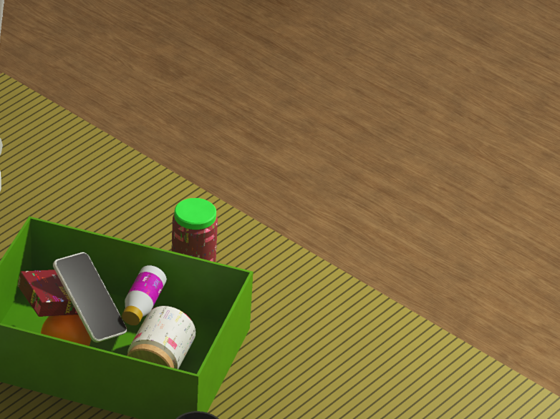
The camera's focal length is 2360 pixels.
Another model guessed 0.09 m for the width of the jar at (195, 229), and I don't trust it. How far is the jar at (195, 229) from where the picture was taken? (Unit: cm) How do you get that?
Physical span ≈ 7.2 cm
Opposite edges: (172, 228), (216, 230)
Apparent span = √((216 - 172)² + (230 - 228)²) = 44 px
Distance from the camera = focal length × physical span / apparent span = 2360 × 7.2 / 44 = 386.2 cm
